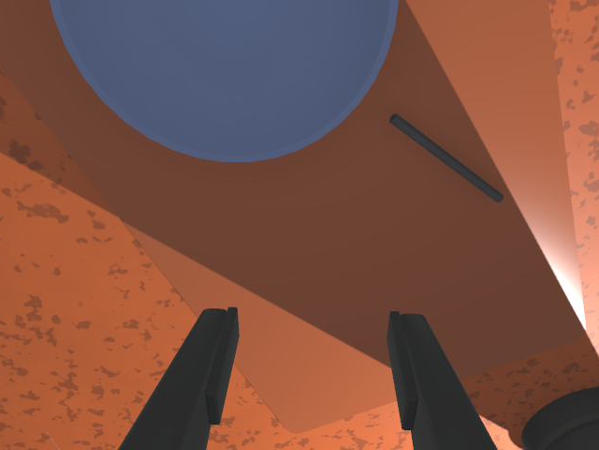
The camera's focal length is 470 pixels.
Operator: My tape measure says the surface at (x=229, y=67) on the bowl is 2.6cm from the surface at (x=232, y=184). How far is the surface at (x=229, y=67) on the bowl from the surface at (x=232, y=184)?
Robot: 2.6cm
